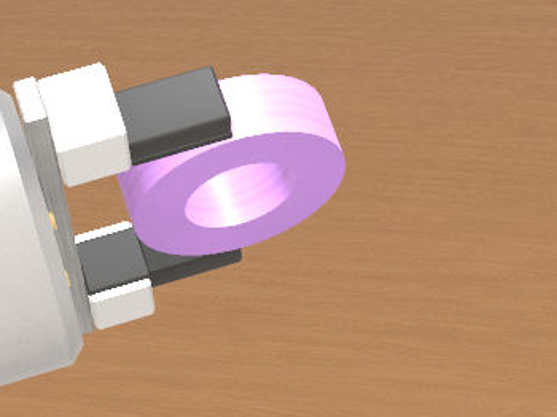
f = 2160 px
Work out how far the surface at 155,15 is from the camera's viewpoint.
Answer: about 3.315 m
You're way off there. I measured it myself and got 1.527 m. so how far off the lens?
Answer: 1.527 m
